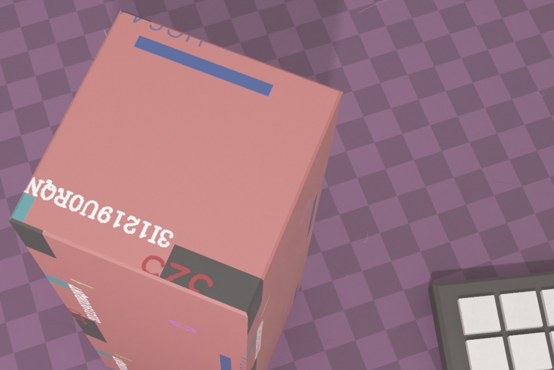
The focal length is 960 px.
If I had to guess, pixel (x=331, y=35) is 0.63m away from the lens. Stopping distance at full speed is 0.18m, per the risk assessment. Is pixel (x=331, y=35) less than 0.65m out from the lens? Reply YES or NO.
YES
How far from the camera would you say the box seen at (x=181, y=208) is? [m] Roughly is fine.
~0.25m
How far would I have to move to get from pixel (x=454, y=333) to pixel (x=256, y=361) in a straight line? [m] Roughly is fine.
~0.12m
